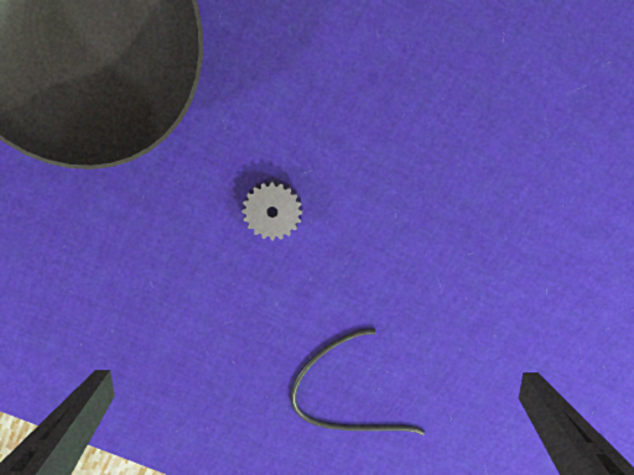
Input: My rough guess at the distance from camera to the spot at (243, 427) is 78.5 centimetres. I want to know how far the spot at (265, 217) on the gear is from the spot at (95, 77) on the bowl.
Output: About 17 centimetres
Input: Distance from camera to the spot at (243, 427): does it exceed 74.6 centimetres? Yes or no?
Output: No
